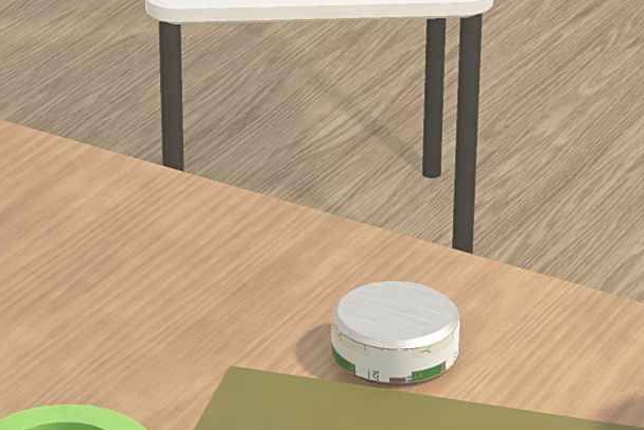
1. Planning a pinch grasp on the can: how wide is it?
about 0.3 ft
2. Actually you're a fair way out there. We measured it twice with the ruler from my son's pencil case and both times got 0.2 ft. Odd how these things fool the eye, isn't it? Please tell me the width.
0.2 ft
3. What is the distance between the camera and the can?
about 4.1 ft
